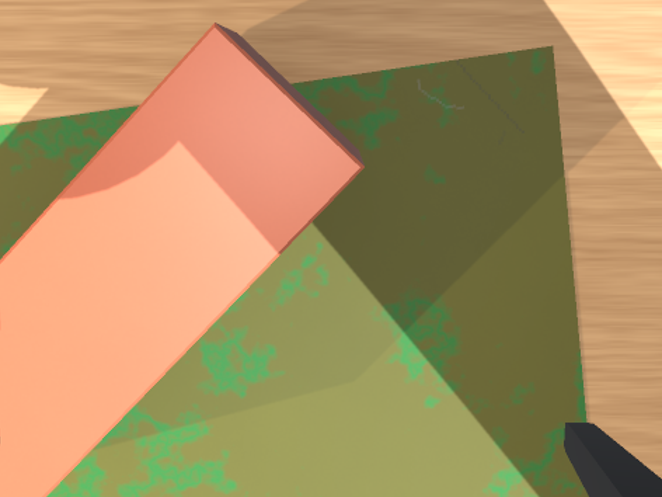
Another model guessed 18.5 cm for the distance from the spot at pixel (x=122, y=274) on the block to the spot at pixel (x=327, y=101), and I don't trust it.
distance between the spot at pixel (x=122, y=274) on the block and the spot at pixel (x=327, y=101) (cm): 6.8
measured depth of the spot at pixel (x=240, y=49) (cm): 15.9
